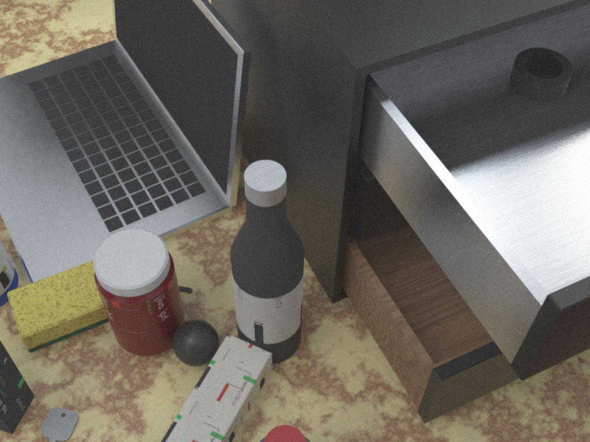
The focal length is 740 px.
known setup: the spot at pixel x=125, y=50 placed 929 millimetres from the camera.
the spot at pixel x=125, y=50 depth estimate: 929 millimetres
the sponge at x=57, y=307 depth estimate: 686 millimetres
